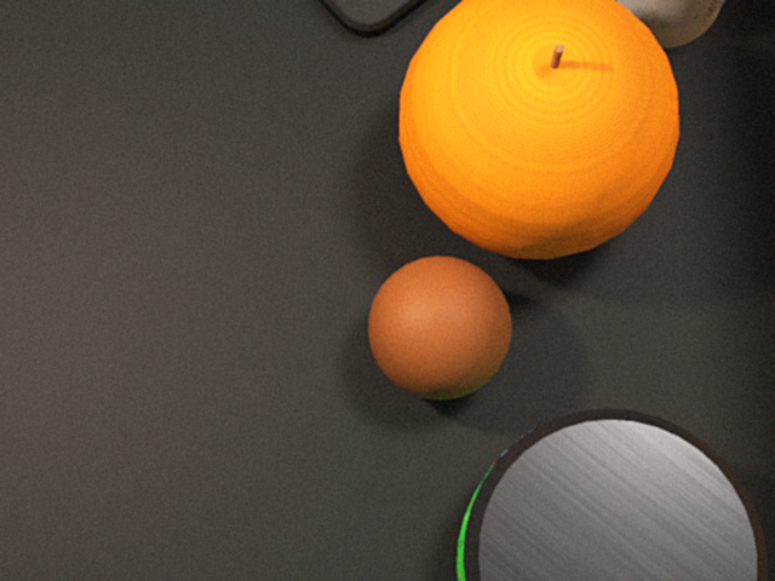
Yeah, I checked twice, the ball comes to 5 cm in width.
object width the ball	5 cm
